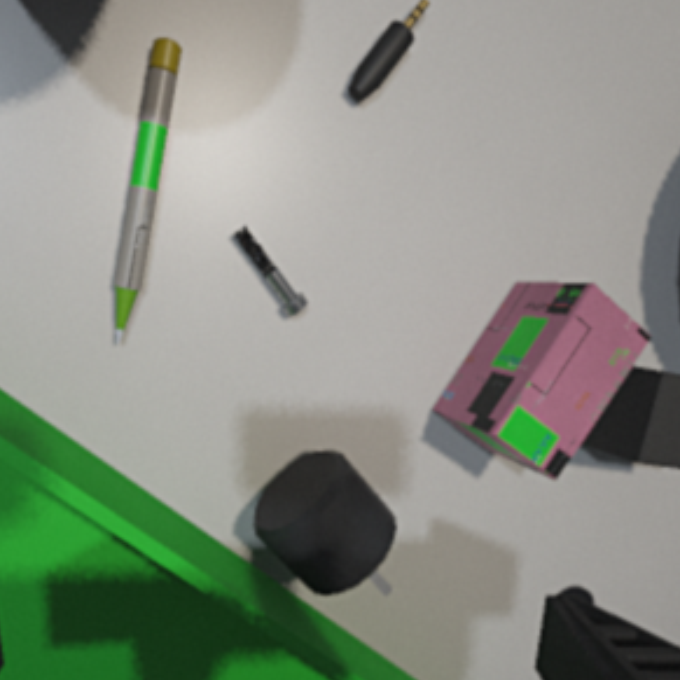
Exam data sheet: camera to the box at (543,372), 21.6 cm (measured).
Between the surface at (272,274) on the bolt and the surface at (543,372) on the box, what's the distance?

around 9.8 cm

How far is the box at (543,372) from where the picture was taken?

21.6 cm

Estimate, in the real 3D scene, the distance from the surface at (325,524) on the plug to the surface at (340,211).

around 11.1 cm

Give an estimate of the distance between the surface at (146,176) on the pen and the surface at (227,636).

around 17.2 cm

